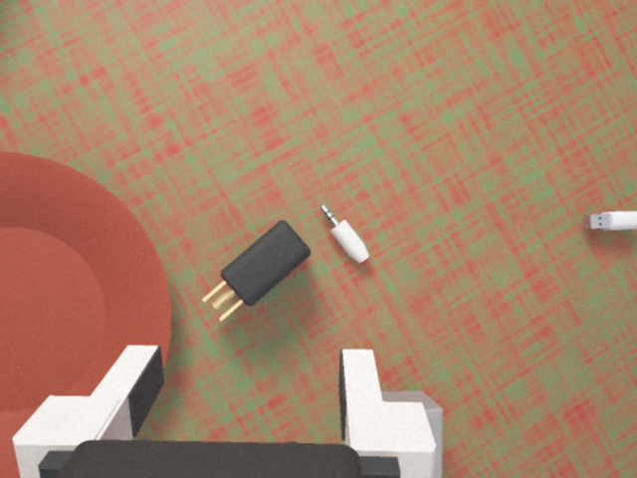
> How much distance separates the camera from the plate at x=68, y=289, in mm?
251
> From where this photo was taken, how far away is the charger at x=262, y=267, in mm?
234
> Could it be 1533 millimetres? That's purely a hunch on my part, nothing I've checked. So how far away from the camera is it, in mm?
234
